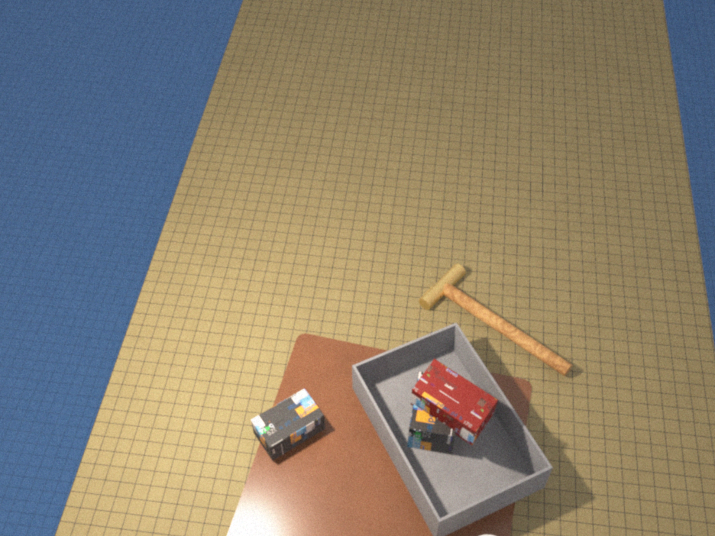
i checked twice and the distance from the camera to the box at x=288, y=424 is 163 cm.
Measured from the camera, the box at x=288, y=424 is 163 cm away.
